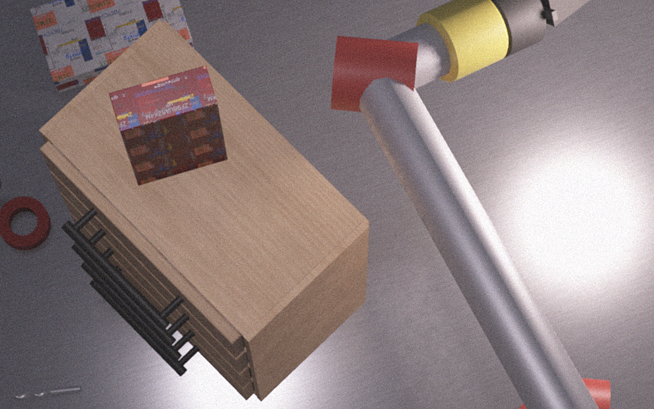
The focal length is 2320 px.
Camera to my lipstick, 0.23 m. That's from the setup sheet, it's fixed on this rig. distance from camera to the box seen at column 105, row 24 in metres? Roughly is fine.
approx. 2.6 m
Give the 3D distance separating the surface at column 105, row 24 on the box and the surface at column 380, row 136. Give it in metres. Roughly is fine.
approx. 0.5 m
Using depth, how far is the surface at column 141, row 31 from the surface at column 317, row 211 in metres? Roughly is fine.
approx. 0.5 m
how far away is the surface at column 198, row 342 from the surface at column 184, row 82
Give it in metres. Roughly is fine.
approx. 0.5 m
